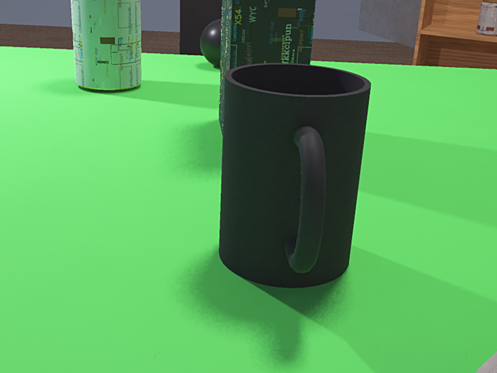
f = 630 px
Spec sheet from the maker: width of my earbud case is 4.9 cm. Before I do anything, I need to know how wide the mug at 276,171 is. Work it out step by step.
Depth ≈ 30.3 cm
Opposite edges: (221, 167), (358, 183)
Apparent span = √((358 - 221)² + (183 - 167)²) = 138 px
Real span = depth × apparent span / focal length = 30.3 × 138 / 630 = 6.6 cm
